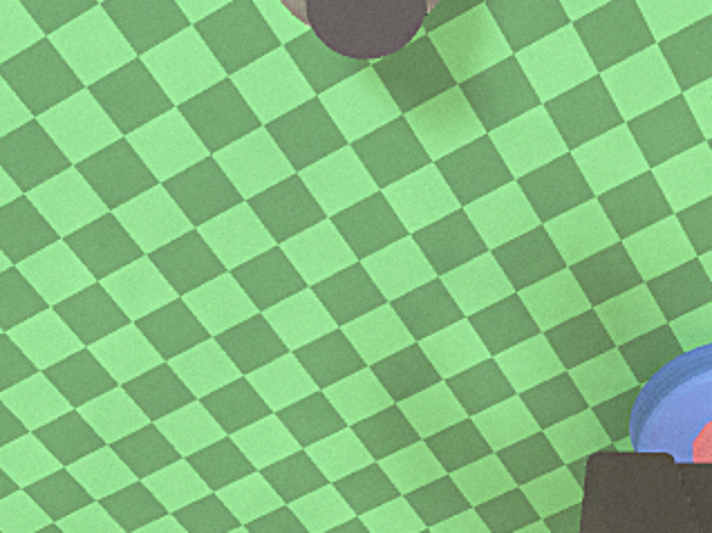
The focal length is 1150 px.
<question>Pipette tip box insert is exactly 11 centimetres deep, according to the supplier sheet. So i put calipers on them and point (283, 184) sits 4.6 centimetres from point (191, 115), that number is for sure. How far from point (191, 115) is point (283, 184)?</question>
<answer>4.6 centimetres</answer>
